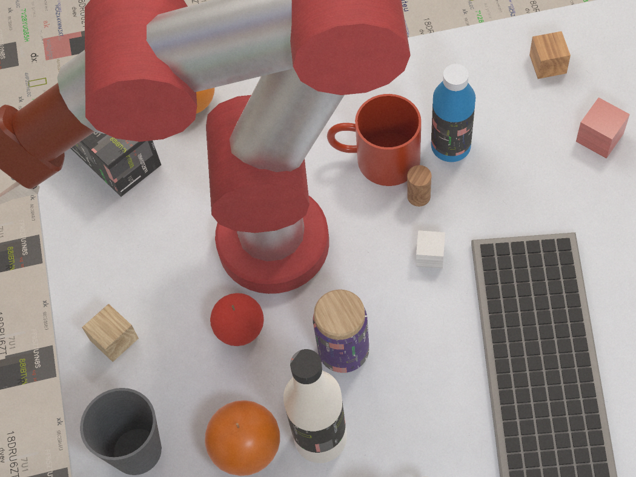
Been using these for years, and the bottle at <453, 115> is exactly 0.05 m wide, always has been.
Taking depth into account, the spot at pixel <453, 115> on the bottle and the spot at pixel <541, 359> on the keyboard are 0.31 m apart.
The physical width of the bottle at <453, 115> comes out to 0.05 m.
